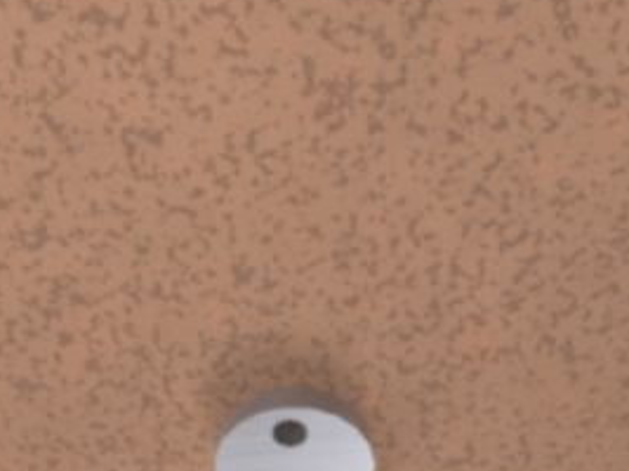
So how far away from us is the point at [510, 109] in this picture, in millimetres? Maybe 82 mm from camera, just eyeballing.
69 mm

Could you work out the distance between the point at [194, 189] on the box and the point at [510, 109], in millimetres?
30 mm

